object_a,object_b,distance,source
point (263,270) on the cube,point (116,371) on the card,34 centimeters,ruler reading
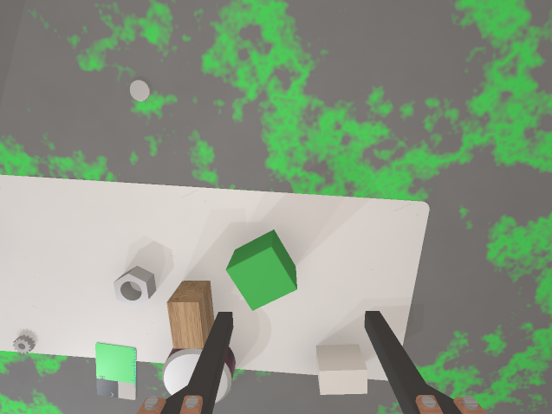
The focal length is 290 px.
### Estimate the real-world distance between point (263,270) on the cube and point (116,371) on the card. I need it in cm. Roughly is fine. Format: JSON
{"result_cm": 34}

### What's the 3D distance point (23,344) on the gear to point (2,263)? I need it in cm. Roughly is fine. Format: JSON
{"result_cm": 14}

